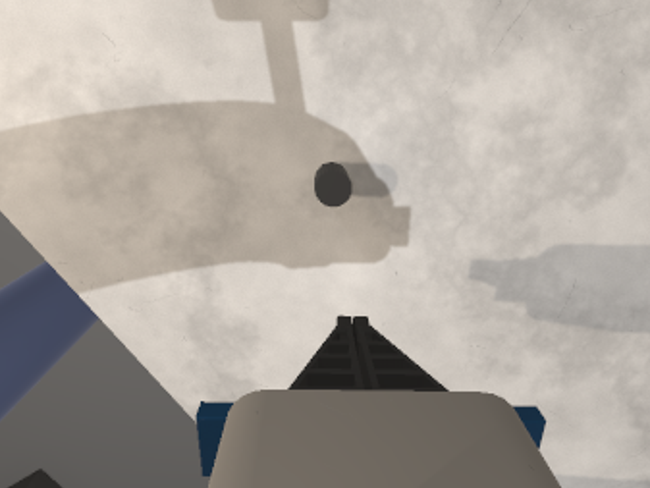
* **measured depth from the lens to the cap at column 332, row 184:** 19 cm
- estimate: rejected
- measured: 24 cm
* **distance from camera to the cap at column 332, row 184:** 24 cm
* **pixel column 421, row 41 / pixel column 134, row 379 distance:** 158 cm
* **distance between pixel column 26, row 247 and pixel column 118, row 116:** 132 cm
